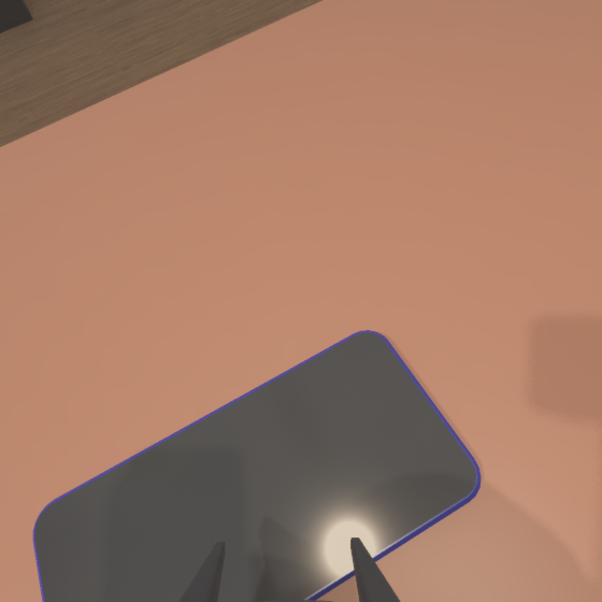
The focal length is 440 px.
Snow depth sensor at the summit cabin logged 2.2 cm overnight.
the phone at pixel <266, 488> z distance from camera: 16.5 cm
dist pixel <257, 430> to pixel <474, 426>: 8.6 cm
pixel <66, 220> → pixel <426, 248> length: 20.9 cm
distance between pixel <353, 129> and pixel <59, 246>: 18.7 cm
